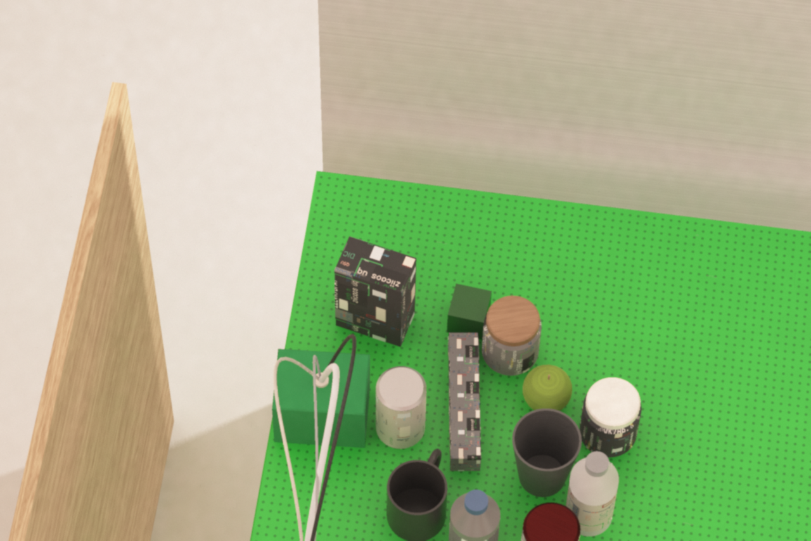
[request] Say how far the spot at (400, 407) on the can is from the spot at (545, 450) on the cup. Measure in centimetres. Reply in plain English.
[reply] 22 cm
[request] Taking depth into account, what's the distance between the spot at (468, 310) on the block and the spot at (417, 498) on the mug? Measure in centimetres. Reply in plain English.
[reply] ~27 cm
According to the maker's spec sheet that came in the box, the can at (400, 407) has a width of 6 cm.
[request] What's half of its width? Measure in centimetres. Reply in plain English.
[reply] It works out to 3 cm.
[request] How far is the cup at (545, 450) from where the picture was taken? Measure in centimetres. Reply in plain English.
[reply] It's 342 cm away.
